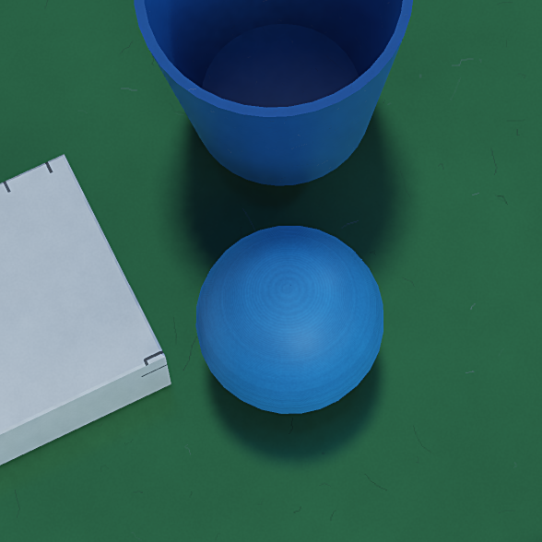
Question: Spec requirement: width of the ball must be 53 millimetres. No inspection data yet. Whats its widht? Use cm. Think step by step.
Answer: Distance from the camera ~ 86.0 cm
Edges: (196, 319), (382, 319)
Apparent span = 382 - 196 = 186 px
Focal length ~ 2890 px
True span = distance from the camera * apparent span / focal length = 86.0 * 186 / 2890 = 5.5 cm
